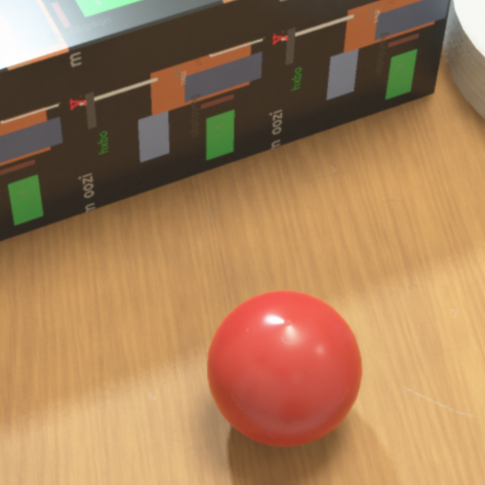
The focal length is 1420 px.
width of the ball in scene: 42 millimeters.
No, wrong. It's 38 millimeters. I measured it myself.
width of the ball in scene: 38 millimeters.
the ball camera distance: 335 millimeters.
